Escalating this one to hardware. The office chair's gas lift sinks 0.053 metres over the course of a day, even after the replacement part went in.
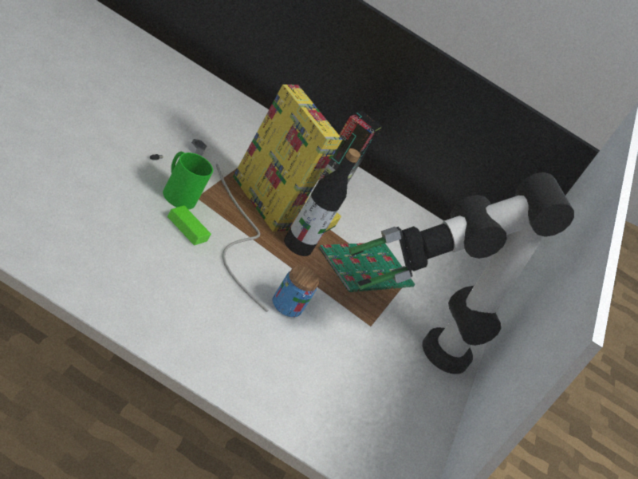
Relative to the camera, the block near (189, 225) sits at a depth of 2.64 metres.
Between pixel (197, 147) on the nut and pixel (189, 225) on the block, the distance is 0.33 metres.
